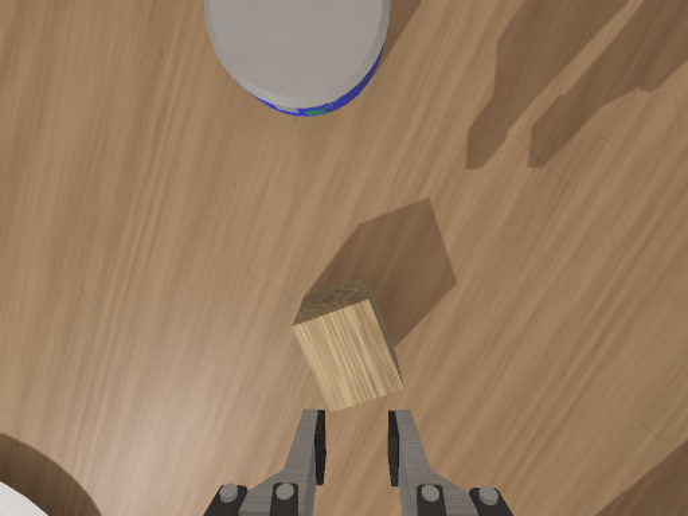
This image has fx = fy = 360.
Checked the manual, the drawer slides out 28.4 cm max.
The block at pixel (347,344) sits 18.5 cm from the camera.
